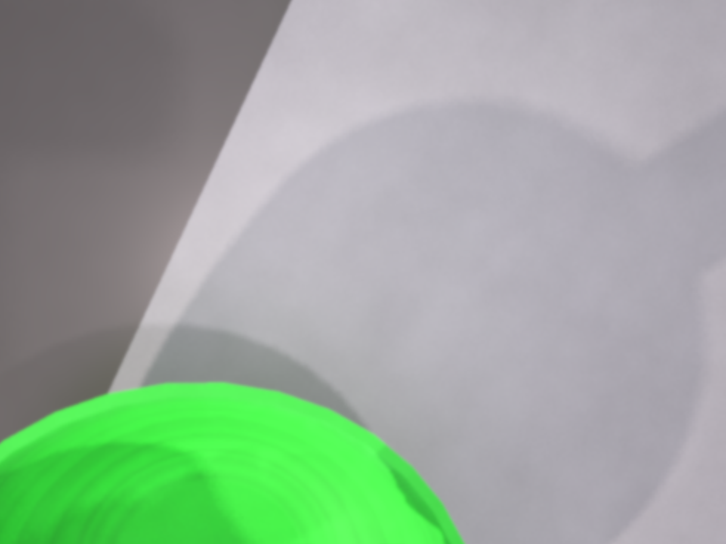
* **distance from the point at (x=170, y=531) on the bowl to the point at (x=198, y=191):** 10.1cm
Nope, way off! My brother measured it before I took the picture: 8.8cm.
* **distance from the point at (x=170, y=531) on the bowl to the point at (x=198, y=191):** 8.8cm
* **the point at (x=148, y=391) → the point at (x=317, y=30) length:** 9.6cm
